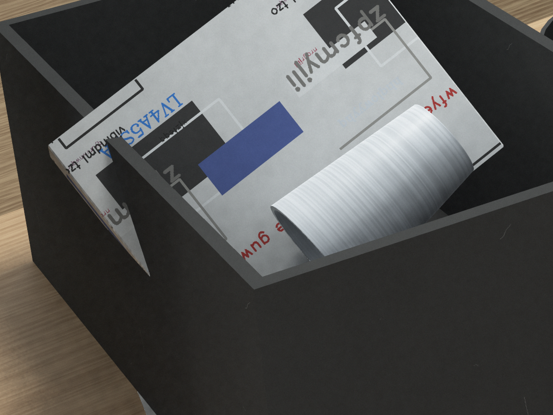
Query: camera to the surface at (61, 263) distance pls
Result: 125.6 cm
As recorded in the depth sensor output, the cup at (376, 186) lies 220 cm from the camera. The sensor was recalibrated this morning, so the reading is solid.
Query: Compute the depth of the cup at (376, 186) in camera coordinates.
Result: 220 cm
